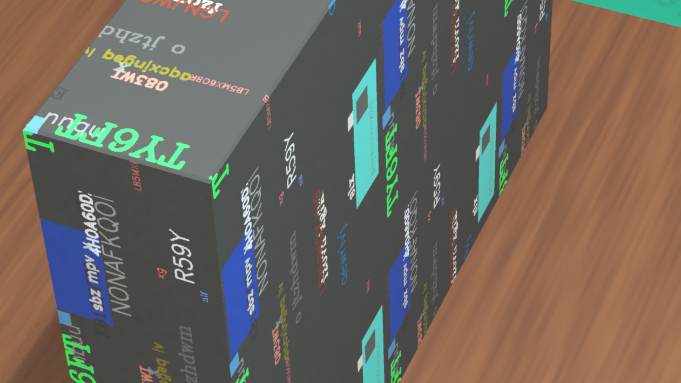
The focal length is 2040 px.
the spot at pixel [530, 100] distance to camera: 821 millimeters
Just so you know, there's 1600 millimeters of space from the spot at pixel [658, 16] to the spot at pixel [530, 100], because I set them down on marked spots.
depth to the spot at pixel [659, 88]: 878 millimeters
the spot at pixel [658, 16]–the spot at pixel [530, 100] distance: 1600 millimeters
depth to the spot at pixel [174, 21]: 582 millimeters
